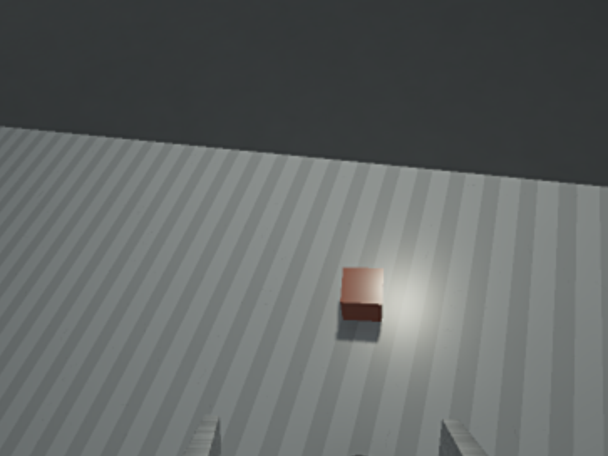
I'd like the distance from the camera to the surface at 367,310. Approximately 371 mm.
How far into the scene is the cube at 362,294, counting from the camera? Approximately 365 mm.
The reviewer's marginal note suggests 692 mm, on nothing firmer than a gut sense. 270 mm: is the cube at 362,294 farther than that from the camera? Yes.
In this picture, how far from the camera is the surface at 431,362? Approximately 357 mm.
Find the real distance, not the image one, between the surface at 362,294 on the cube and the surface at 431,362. Approximately 79 mm.
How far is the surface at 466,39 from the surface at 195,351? Approximately 1845 mm.
